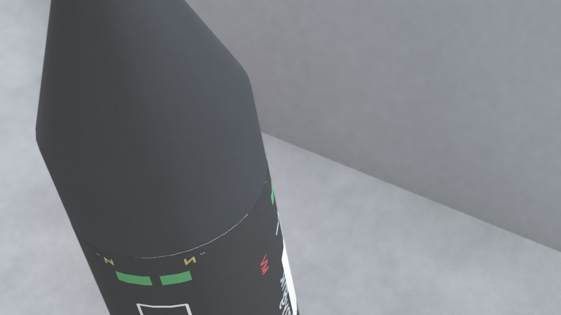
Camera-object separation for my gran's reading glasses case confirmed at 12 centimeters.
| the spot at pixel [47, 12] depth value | 73.8 centimeters. |
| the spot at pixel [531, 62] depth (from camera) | 41.2 centimeters. |
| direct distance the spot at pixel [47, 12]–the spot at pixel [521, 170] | 43.6 centimeters. |
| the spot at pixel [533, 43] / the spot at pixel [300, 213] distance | 17.9 centimeters. |
